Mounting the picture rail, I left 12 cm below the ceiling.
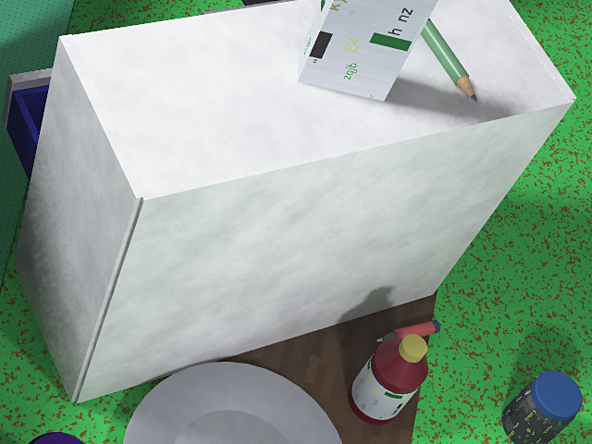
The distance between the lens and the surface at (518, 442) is 150.8 cm.
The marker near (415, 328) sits 155.2 cm from the camera.
